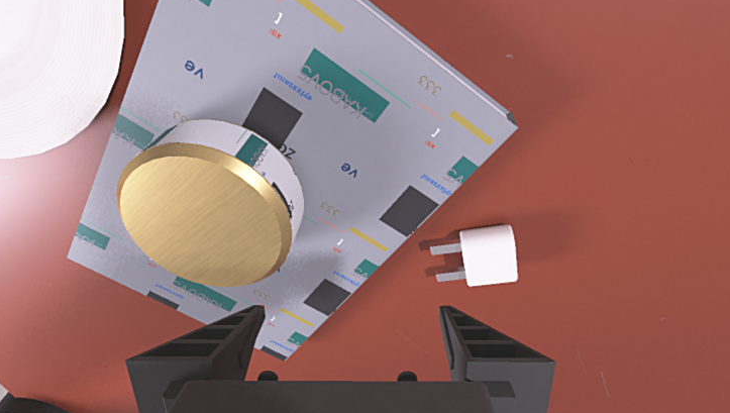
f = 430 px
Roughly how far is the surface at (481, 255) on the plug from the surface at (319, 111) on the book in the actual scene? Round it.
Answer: 12 cm
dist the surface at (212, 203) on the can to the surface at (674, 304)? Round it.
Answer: 29 cm
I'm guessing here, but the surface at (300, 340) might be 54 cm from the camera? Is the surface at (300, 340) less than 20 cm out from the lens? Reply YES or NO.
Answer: NO
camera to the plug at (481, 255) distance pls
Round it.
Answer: 24 cm
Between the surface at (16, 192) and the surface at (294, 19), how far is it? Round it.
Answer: 22 cm
